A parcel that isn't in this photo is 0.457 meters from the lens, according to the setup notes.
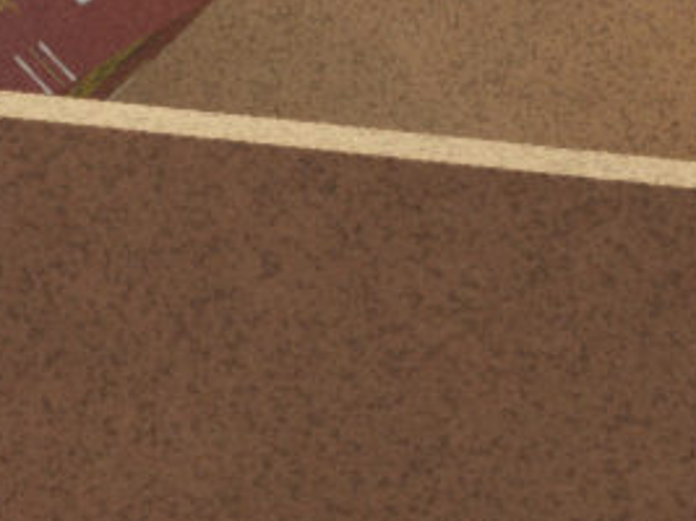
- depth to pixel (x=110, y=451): 0.475 meters
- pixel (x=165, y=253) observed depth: 0.461 meters
